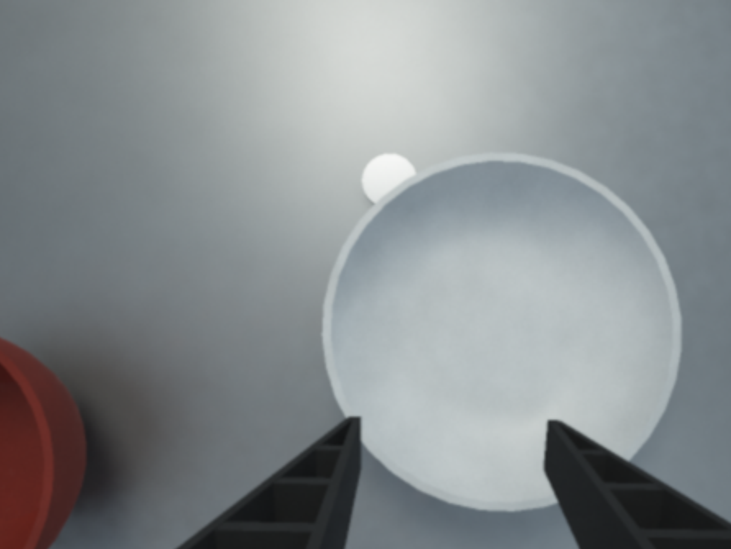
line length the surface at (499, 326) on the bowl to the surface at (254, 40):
6.6 inches.
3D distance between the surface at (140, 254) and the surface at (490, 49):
7 inches.
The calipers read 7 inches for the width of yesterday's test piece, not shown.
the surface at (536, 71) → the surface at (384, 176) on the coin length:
3.3 inches.
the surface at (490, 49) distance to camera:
7.9 inches.
